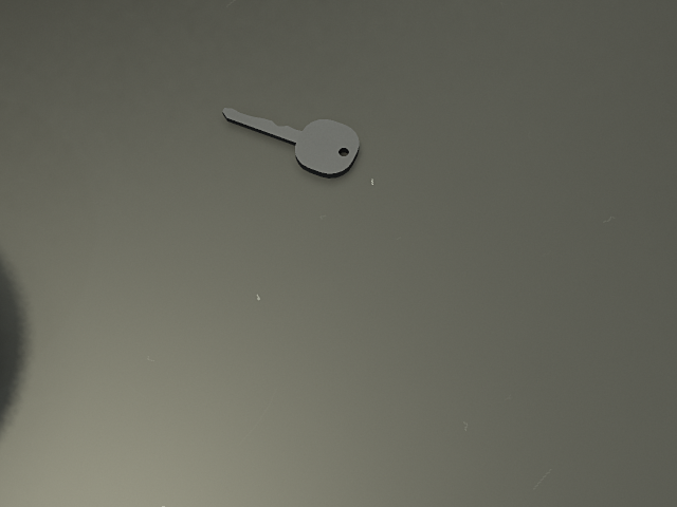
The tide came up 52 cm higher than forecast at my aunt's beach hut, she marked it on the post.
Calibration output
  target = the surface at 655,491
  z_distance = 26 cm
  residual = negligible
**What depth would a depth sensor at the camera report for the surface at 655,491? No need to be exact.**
26 cm

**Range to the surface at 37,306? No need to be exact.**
28 cm

